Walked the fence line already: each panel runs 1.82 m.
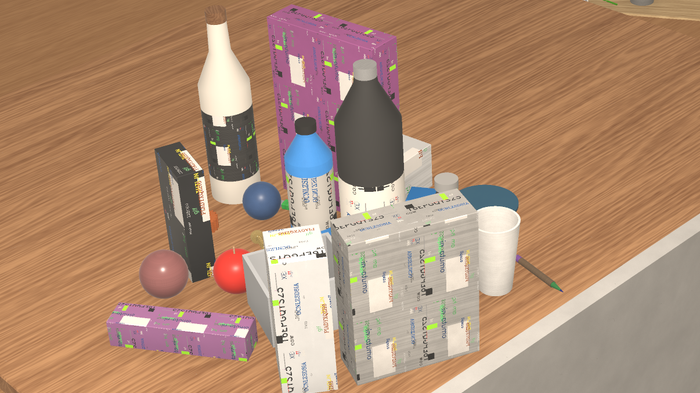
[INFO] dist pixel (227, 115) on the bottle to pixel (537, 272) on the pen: 0.5 m
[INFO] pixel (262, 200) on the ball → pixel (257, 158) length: 0.1 m
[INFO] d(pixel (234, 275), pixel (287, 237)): 0.23 m
